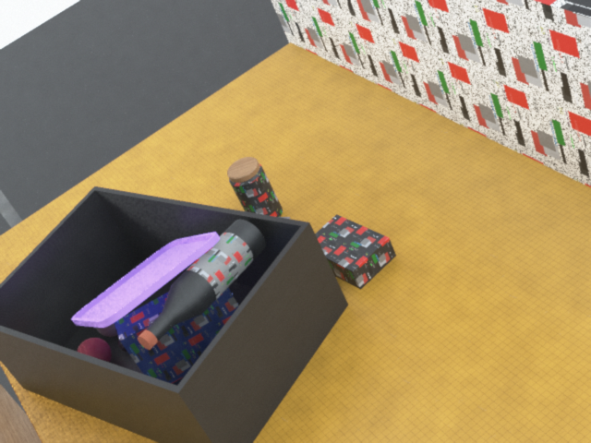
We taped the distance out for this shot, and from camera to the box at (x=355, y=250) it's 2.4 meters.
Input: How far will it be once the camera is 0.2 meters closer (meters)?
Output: 2.2
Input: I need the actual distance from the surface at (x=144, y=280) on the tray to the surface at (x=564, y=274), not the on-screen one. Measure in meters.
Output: 1
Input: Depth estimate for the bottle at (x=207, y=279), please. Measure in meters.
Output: 2.17
